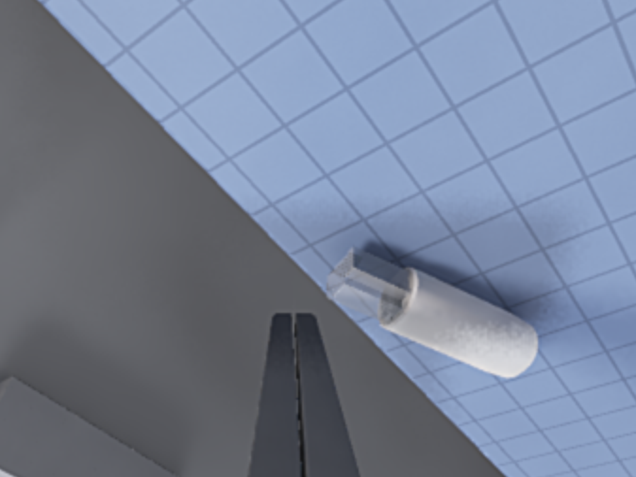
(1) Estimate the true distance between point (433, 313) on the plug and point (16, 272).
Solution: 1226 millimetres
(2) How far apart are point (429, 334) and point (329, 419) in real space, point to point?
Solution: 42 millimetres
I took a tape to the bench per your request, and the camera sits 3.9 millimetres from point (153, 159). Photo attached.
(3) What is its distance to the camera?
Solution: About 975 millimetres, going by the photo. Is 3.9 millimetres a typo?
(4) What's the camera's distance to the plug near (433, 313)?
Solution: 132 millimetres
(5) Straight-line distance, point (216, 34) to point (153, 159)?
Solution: 912 millimetres
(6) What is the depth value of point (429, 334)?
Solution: 135 millimetres
